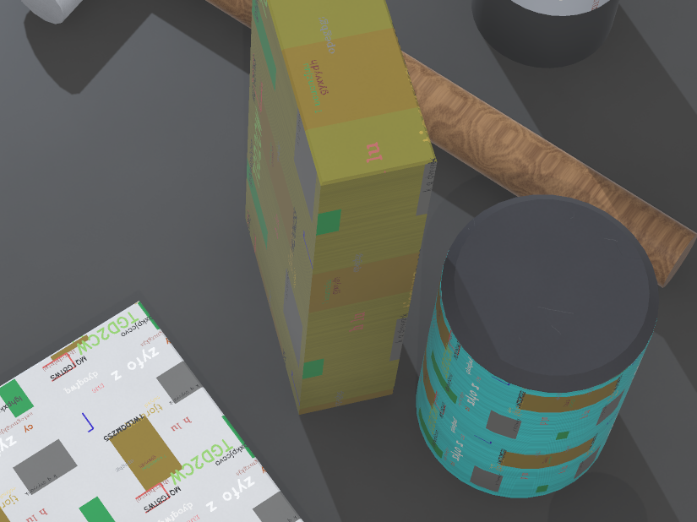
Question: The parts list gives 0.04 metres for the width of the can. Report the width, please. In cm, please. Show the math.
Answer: Real size = 4.0 cm (as stated)
So the width is 4.0 cm.
